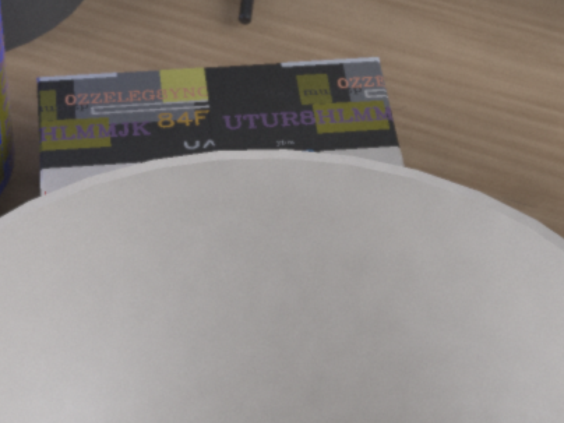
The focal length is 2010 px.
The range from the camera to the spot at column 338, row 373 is 473 millimetres.
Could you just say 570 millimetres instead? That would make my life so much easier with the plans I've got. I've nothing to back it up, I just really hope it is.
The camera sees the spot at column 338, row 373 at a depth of 473 millimetres.
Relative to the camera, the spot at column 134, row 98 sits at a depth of 527 millimetres.
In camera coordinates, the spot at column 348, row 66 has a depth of 538 millimetres.
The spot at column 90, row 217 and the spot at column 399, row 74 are 153 millimetres apart.
